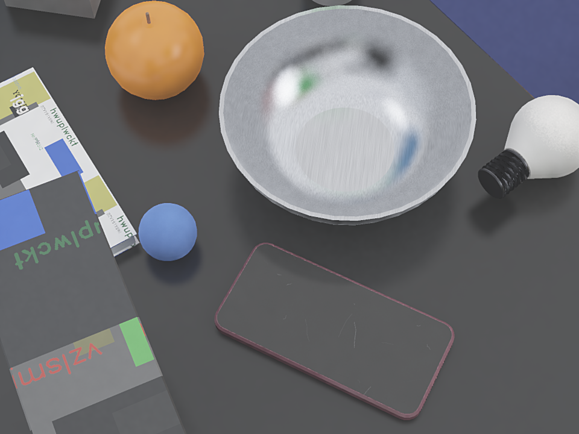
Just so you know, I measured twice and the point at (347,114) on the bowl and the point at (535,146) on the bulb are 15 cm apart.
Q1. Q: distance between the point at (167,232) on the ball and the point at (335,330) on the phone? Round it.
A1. 13 cm

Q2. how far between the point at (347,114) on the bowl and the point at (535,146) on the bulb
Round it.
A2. No need to estimate: it's 15 cm.

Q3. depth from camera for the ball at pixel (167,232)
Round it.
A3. That's 78 cm.

